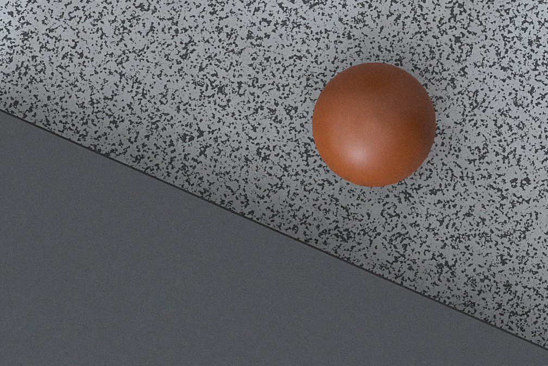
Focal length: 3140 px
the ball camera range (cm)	112.9
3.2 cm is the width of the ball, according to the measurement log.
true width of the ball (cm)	3.2
